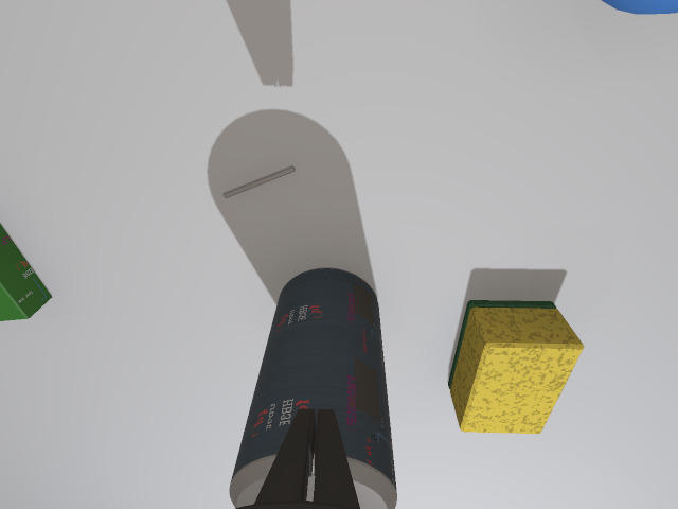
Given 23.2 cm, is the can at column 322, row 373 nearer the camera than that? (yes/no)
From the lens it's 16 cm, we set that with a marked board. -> yes
